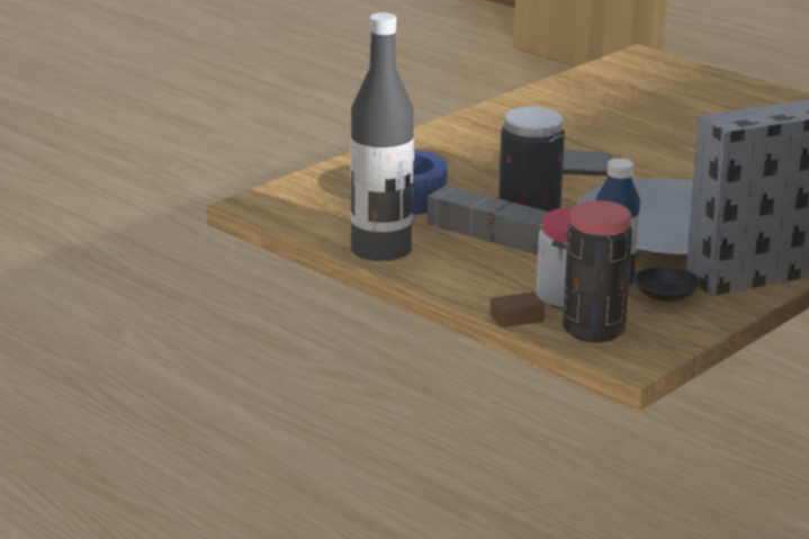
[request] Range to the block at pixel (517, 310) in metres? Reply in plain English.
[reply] I'd say 2.09 metres.
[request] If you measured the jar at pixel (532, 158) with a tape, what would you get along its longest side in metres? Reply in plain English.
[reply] It's 0.13 metres long.
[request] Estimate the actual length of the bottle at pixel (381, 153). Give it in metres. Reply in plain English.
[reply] My estimate is 0.31 metres.
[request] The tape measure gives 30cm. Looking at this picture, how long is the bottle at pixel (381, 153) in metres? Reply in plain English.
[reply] 0.3 metres.
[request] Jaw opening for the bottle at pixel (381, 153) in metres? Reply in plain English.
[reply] 0.07 metres wide.
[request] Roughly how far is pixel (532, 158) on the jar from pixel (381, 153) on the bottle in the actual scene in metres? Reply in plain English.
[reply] 0.23 metres
